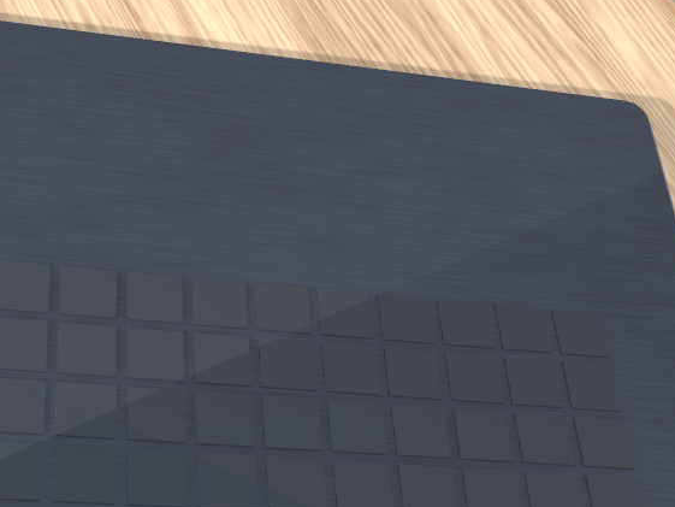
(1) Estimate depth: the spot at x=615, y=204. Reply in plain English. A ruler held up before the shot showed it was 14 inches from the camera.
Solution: The range from the camera to the spot at x=615, y=204 is 14 inches.
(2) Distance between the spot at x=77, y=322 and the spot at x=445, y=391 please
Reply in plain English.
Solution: As the crow flies, the spot at x=77, y=322 to the spot at x=445, y=391 is 3.1 inches.
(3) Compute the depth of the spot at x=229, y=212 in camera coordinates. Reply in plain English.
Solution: The depth of the spot at x=229, y=212 is 12.6 inches.
